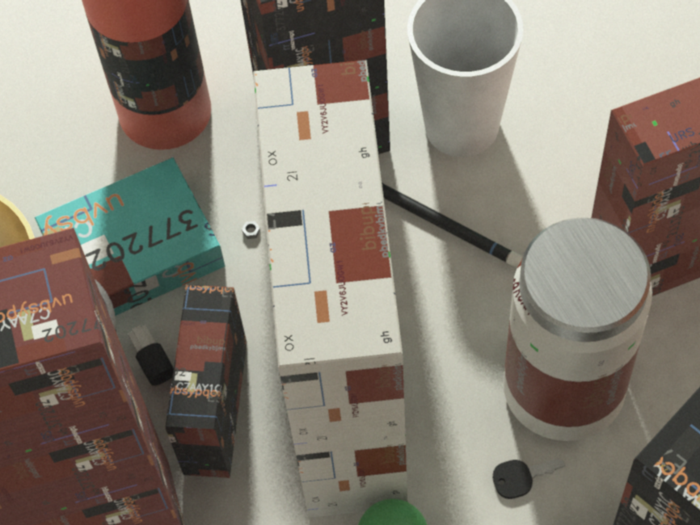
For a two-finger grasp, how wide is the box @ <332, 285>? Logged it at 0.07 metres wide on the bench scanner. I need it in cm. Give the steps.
True span ≈ 7.0 cm (given)
Answer: 7.0 cm
